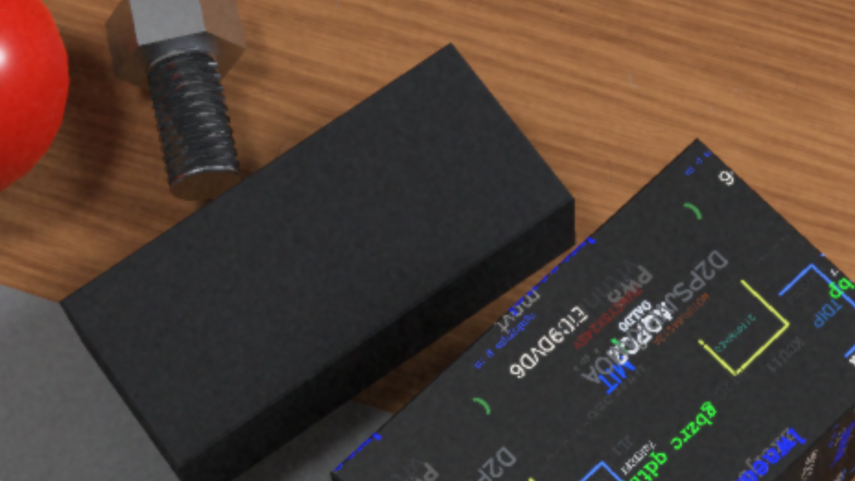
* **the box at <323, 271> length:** 4.8 inches.
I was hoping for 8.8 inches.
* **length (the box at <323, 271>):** 4.8 inches.
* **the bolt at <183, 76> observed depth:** 27.4 inches.
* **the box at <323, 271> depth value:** 26.1 inches.
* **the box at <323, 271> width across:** 2.4 inches.
